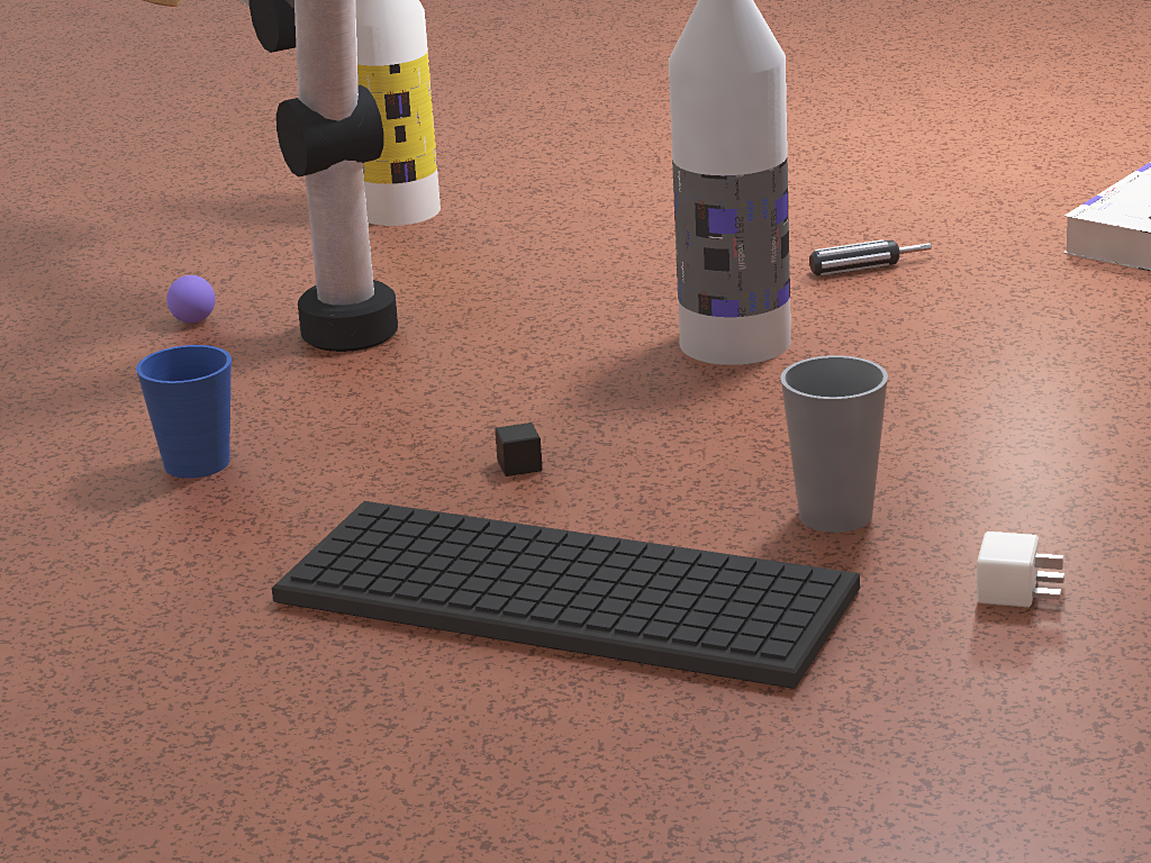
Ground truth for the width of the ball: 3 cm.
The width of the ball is 3 cm.
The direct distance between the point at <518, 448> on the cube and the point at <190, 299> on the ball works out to 33 cm.
